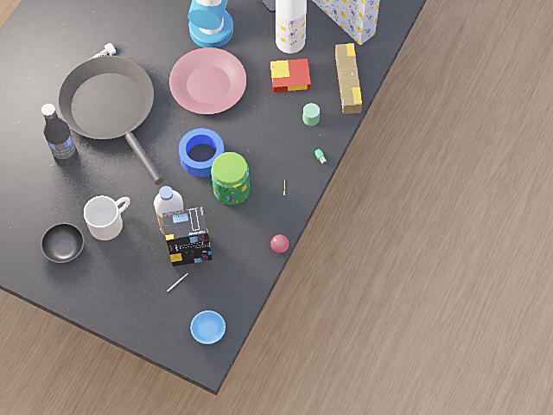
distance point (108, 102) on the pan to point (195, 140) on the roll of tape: 0.26 m
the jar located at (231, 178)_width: 0.08 m
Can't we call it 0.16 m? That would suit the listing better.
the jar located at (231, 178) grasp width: 0.08 m
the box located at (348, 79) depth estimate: 2.78 m
